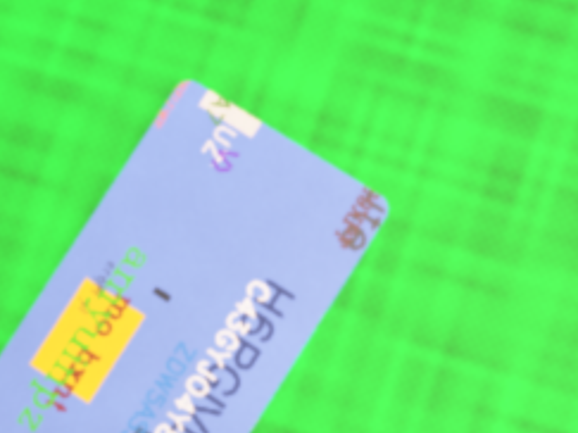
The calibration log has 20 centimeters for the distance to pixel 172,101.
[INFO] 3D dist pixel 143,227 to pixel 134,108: 2 centimeters
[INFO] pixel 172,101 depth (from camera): 20 centimeters
